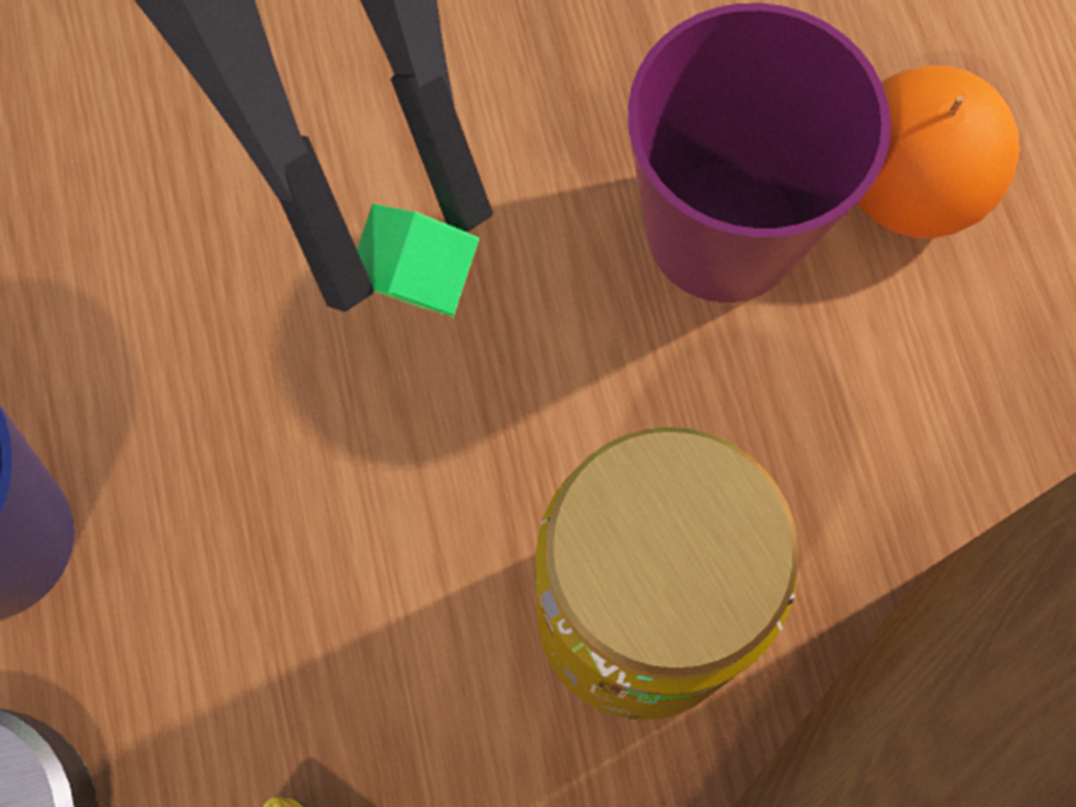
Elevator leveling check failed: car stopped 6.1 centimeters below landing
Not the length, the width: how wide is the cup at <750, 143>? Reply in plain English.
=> Close to 9.6 centimeters.
